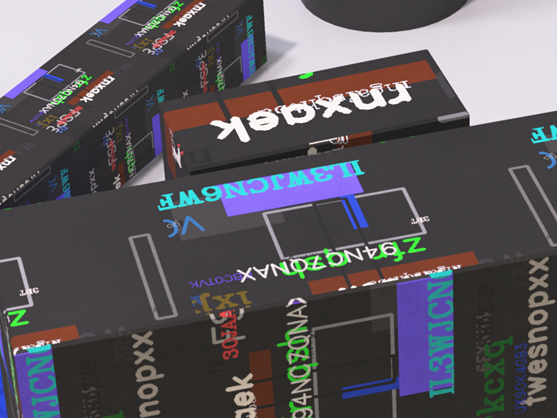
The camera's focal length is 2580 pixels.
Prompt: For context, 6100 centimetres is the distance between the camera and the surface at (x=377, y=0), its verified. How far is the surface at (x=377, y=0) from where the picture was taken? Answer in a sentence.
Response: About 108.7 centimetres, going by the photo. Is 6100 centimetres a typo?

